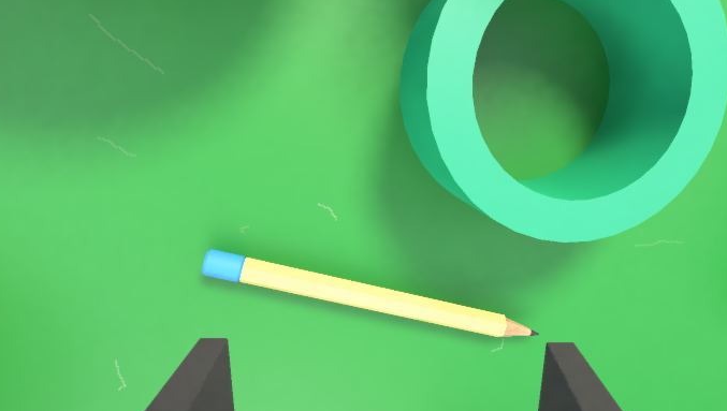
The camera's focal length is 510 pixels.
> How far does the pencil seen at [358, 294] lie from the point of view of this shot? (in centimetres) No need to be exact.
approximately 21 cm
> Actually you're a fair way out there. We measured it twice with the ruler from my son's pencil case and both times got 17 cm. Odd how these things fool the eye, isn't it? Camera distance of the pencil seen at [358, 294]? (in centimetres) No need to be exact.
17 cm
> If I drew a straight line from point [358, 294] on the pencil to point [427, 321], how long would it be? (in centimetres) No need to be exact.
approximately 3 cm
